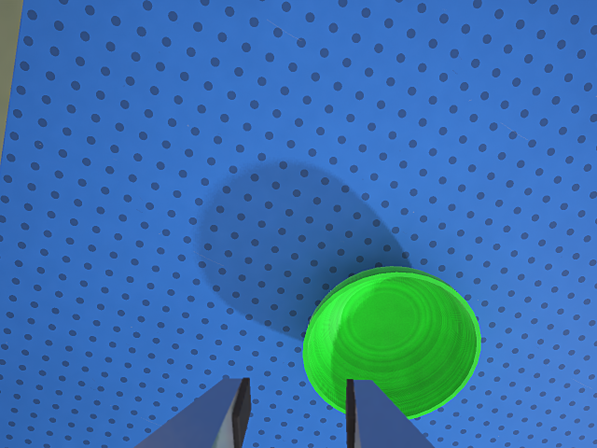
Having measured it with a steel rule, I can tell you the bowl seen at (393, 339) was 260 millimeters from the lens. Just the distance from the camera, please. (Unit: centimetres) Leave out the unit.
26
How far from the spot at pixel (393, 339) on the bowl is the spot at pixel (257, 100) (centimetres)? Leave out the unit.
16.4
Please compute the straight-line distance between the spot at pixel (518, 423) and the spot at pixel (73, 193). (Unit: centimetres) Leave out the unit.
32.3
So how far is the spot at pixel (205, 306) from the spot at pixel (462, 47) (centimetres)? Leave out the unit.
20.5
